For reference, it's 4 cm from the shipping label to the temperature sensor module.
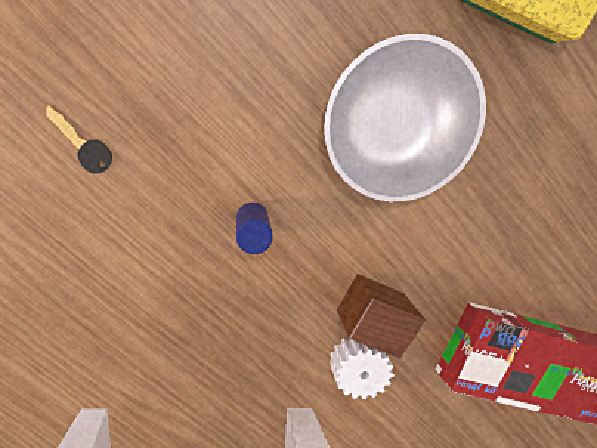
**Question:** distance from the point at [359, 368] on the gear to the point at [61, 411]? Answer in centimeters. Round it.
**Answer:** 24

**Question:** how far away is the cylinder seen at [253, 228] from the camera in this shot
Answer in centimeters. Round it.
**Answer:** 27

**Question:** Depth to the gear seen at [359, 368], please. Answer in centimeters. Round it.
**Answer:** 33

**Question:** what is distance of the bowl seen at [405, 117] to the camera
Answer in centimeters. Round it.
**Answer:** 31

